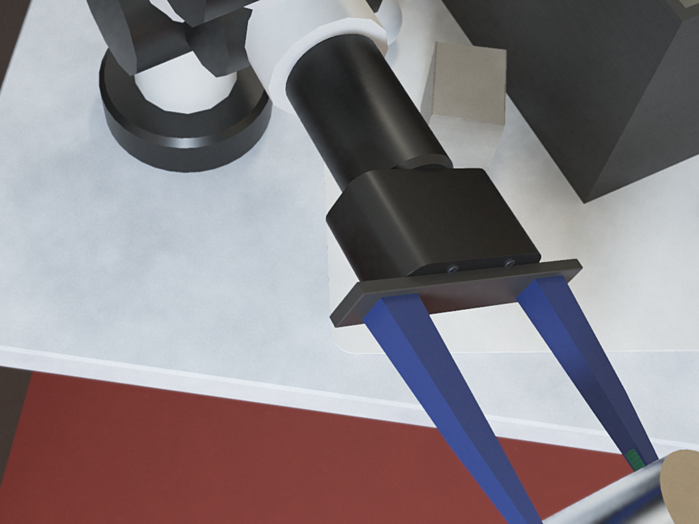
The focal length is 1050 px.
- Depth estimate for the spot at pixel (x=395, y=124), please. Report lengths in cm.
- About 44.6 centimetres.
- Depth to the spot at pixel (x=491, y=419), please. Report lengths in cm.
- Depth: 58.7 centimetres.
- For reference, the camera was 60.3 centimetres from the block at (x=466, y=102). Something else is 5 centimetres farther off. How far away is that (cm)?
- Going by the figure you gave, it's 65.3 centimetres.
